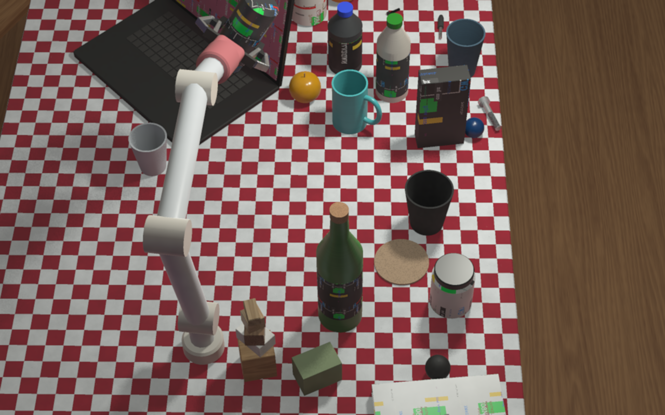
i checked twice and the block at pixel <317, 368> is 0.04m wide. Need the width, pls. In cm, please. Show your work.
Actual size = 4.0 cm (your figure)
Answer: 4.0 cm
